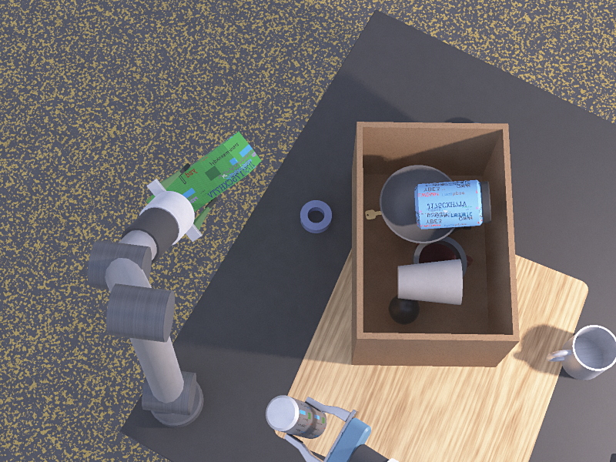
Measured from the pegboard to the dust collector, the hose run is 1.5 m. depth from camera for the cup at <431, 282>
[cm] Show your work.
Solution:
True span ≈ 6.4 cm
Opposite edges: (430, 262), (430, 301)
Apparent span = 301 - 262 = 39 px
Focal length ≈ 1010 px
Distance from the camera = focal length · true span / apparent span = 1010 · 6.4 / 39 = 165.7 cm
